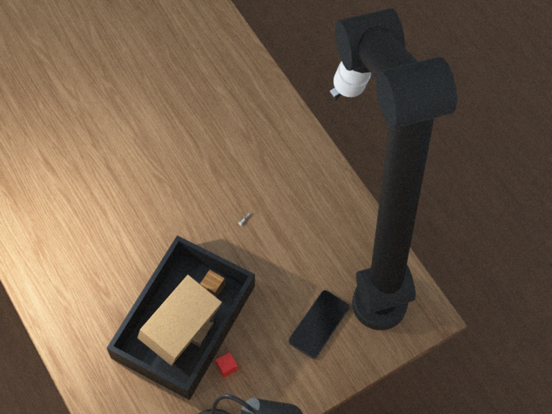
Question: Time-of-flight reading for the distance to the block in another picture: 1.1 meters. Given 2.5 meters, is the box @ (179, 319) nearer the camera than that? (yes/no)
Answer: Yes

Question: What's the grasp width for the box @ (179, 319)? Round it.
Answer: 0.1 meters

